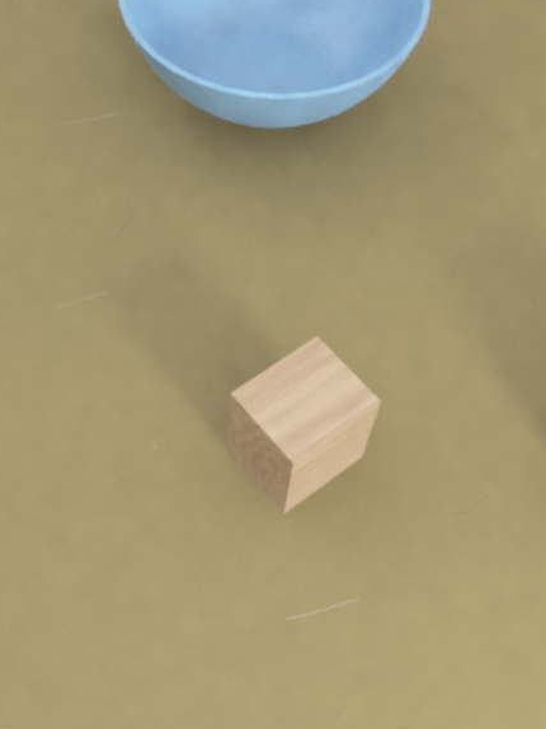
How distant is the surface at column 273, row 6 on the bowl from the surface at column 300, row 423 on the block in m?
Approx. 0.279 meters.
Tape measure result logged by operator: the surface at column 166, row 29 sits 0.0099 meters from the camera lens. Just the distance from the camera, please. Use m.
Roughly 0.471 meters. The 0.0099 meters figure must have the wrong number or unit.
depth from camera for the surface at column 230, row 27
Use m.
Approx. 0.495 meters.
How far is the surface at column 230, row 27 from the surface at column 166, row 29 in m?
Approx. 0.04 meters.
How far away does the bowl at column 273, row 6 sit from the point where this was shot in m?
Approx. 0.5 meters.
